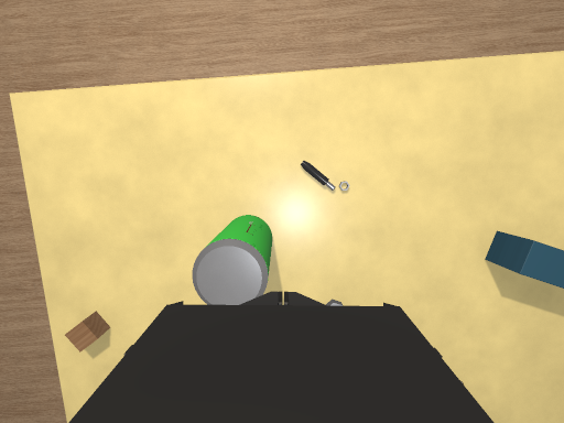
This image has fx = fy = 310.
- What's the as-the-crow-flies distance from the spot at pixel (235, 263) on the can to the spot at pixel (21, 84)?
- About 129.2 cm
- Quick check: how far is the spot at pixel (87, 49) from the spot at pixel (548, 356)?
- About 138.5 cm
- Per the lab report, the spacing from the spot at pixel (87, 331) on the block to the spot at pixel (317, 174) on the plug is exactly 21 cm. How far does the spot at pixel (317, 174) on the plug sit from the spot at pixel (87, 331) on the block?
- 21 cm
